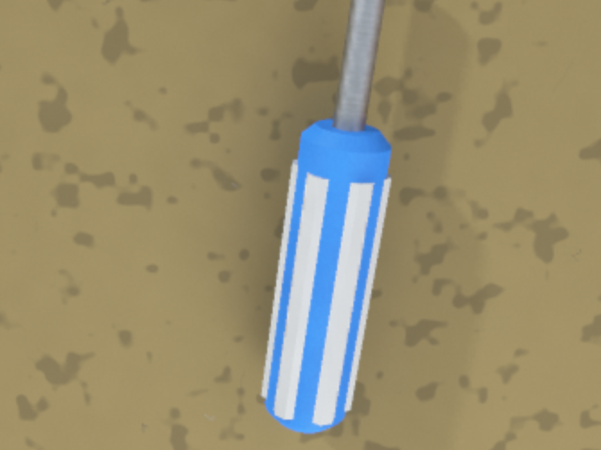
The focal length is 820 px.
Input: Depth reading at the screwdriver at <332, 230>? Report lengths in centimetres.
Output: 18.6 cm
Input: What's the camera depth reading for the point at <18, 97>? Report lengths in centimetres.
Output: 19.5 cm
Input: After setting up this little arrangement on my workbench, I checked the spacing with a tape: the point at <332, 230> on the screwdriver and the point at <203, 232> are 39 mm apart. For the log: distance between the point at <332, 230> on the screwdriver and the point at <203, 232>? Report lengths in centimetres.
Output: 3.9 cm
